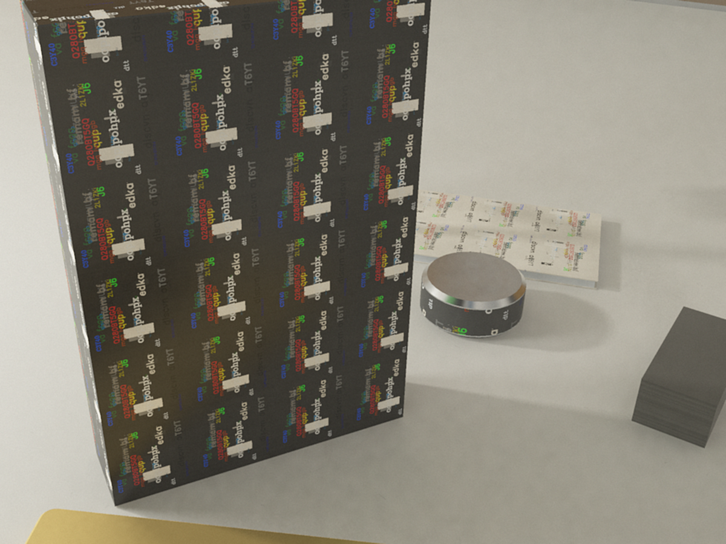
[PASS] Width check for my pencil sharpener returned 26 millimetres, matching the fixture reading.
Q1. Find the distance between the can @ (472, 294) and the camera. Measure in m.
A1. 0.711 meters

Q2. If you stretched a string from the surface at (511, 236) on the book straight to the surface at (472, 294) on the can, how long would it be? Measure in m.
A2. 0.154 meters

